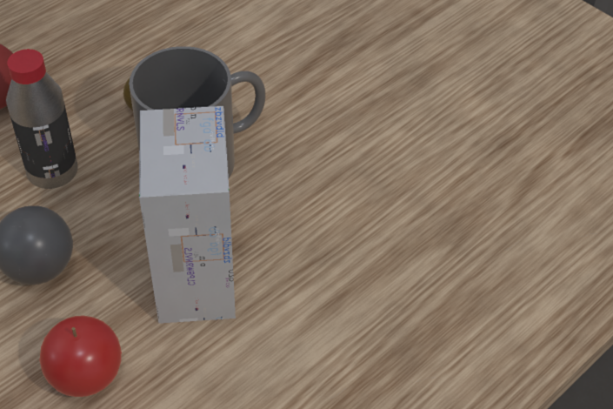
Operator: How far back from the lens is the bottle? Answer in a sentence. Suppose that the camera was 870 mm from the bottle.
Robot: That's 870 mm.
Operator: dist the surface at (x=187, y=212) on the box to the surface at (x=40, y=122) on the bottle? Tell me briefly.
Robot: 209 mm
